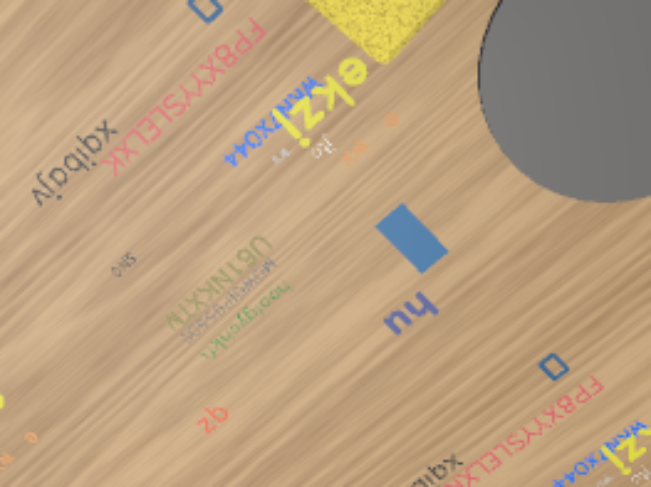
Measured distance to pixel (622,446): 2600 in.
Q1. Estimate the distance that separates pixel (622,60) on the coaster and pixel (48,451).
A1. 9.8 in

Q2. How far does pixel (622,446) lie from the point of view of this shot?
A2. About 15.3 in, going by the photo. Is 2600 in a typo?

